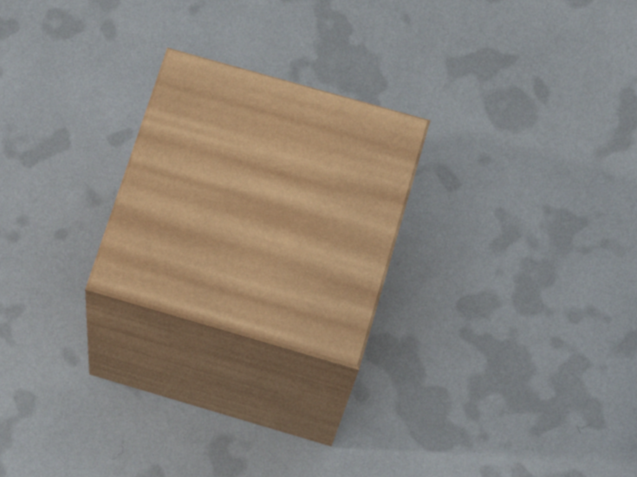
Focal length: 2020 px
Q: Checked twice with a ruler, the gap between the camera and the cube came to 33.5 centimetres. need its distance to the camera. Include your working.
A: Depth = 33.5 cm (your figure)
There's nothing to calculate: the depth is 33.5 cm.
